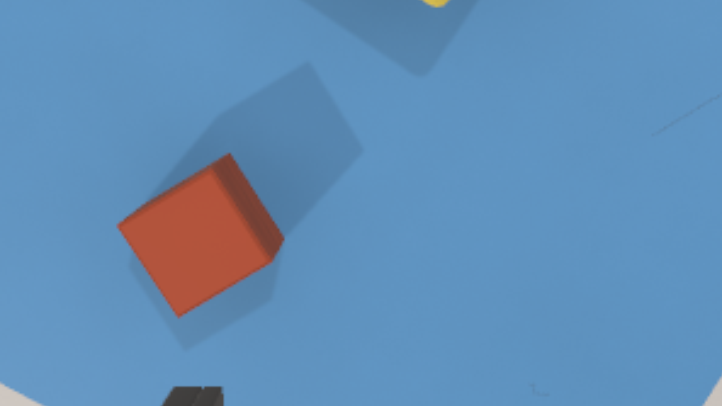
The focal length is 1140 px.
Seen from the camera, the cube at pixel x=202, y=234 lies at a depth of 23.9 cm.
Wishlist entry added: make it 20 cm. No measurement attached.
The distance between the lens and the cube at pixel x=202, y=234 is 23.9 cm.
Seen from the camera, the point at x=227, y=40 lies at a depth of 25.4 cm.
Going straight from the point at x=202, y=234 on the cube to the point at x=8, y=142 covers 5.4 cm.
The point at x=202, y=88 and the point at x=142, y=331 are 5.8 cm apart.
